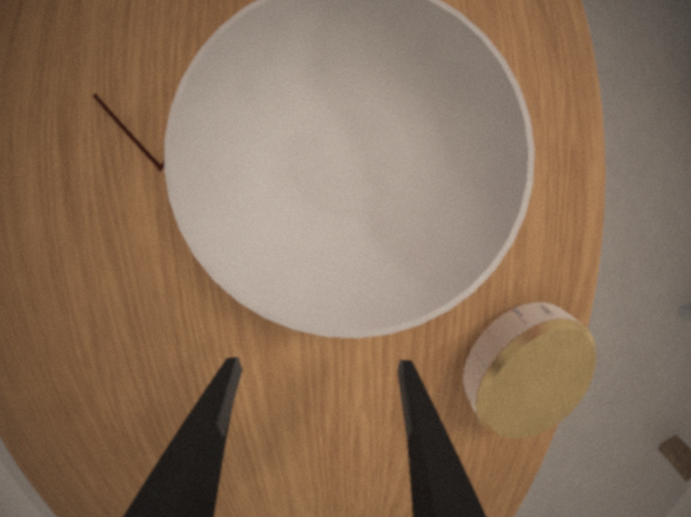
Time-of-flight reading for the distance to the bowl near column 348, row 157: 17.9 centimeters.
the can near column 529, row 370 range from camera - 17 centimeters.
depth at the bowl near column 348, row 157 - 17.9 centimeters.
